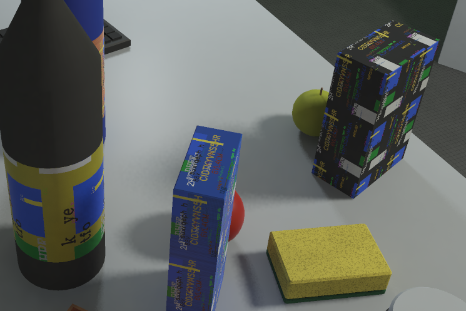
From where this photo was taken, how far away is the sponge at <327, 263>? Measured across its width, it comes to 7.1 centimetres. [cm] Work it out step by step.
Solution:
Actual size = 7.1 cm (from the question)
Endpoints: (325, 226), (332, 298)
Apparent size = √((332 - 325)² + (298 - 226)²) = 72 px
Focal length ≈ 670 px
Distance from the camera = focal length × actual size / apparent size = 670 × 7.1 / 72 = 66.1 cm
